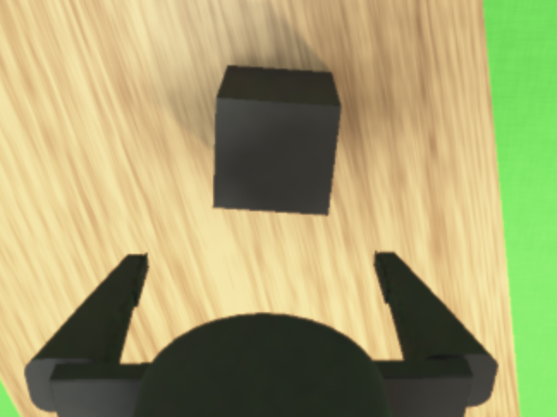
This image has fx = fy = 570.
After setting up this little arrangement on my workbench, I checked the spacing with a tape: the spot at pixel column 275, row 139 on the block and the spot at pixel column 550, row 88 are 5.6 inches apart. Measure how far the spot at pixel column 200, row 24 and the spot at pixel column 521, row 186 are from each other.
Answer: 7.2 inches
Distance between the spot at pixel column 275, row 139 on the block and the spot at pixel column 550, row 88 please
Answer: 5.6 inches
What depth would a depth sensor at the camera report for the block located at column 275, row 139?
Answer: 9.1 inches
